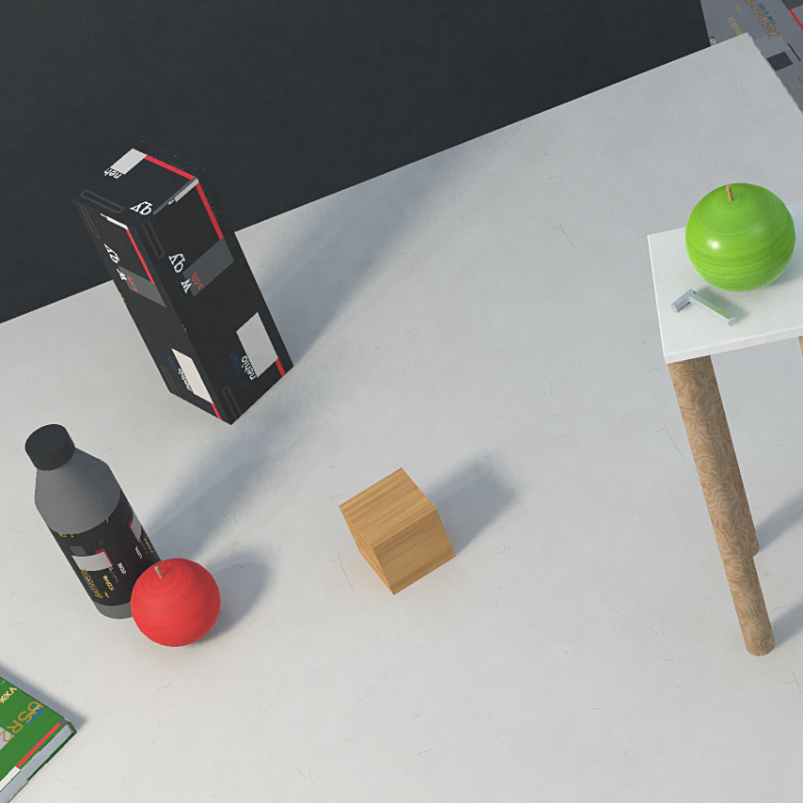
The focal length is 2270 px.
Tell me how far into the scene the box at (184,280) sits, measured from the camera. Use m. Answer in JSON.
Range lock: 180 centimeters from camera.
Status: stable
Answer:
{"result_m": 1.8}
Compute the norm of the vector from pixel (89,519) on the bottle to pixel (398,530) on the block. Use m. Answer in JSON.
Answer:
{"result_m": 0.23}
